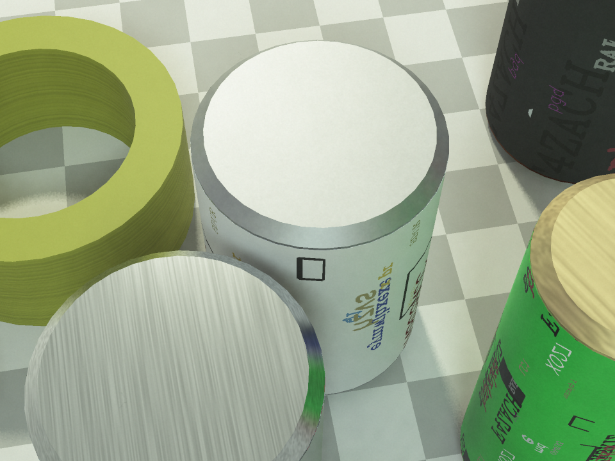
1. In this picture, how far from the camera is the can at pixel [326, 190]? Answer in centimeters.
27.5 cm
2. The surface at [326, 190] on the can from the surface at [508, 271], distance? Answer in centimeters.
13.7 cm
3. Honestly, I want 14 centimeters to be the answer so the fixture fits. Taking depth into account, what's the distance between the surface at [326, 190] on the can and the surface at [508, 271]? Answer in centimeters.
13.7 cm
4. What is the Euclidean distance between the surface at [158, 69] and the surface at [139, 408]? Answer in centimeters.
17.1 cm
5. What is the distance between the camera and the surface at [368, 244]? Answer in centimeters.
27.2 cm
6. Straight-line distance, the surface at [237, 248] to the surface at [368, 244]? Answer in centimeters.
3.8 cm
